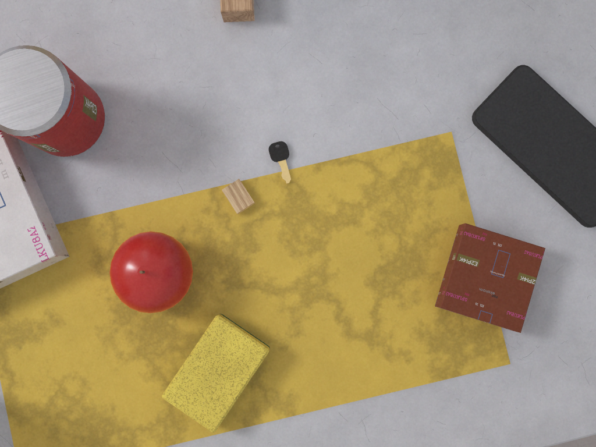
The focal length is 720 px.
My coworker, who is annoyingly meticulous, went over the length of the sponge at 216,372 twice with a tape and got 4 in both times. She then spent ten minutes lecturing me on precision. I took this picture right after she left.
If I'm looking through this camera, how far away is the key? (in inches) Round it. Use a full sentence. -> The key is at a depth of 30 in.
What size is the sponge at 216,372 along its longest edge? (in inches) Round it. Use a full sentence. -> The true length of the sponge at 216,372, not its pixel size, is 4 in.
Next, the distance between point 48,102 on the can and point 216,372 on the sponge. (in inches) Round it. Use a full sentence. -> The vector from point 48,102 on the can to point 216,372 on the sponge has a length of 12 in.
